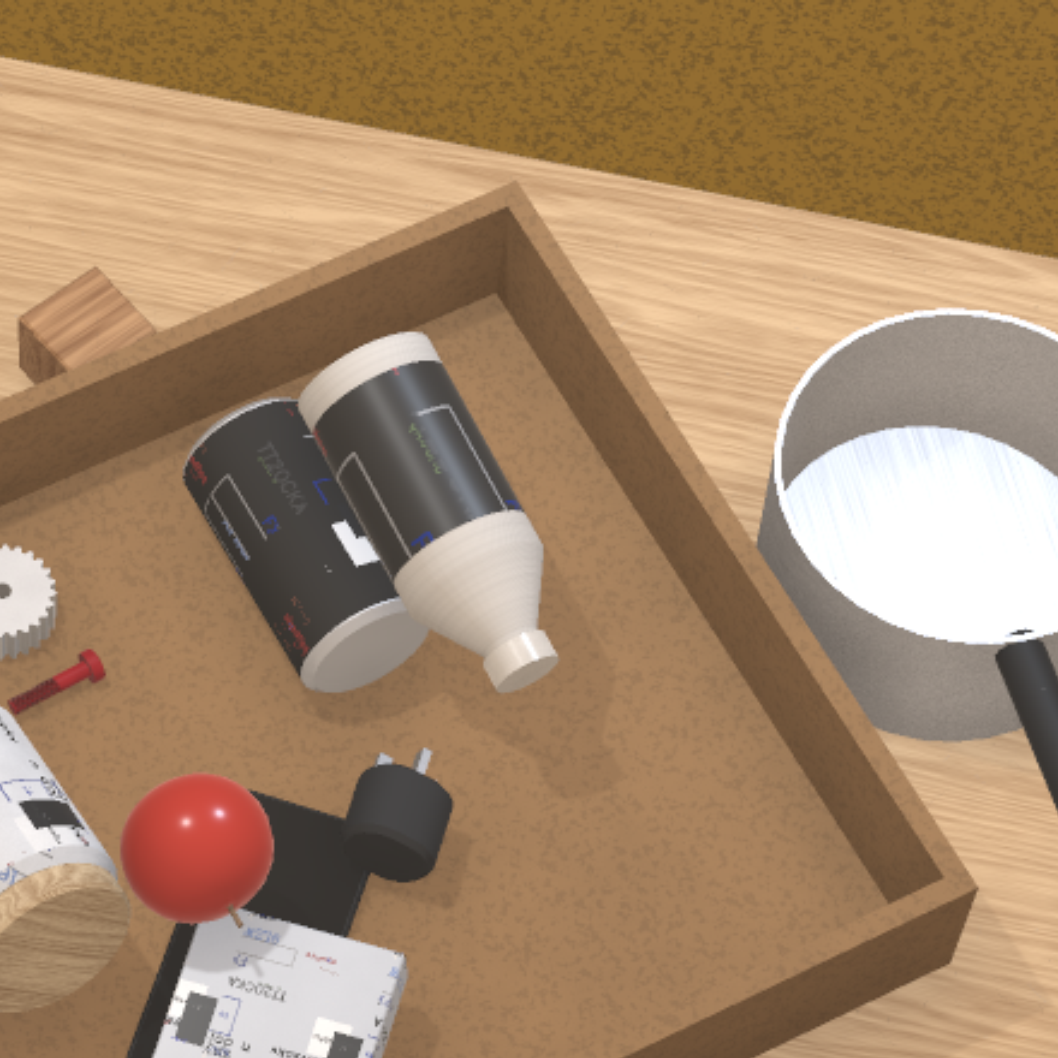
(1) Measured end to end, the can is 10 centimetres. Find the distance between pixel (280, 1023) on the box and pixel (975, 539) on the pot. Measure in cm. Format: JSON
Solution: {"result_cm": 31}
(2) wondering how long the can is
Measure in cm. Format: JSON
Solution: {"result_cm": 10}
